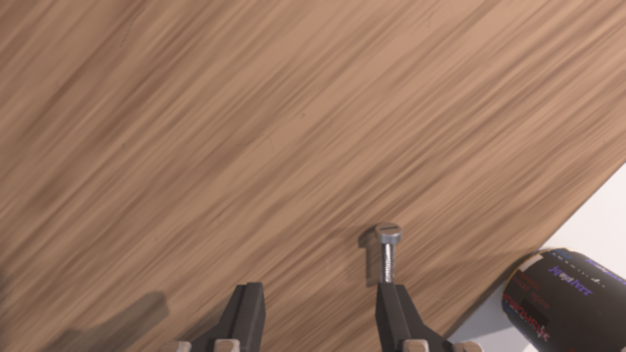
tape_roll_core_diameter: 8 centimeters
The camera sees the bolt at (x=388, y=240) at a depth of 17 centimeters.
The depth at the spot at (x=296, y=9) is 14 centimeters.
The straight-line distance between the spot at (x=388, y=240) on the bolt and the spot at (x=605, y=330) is 11 centimeters.
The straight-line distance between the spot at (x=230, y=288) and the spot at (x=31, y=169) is 11 centimeters.
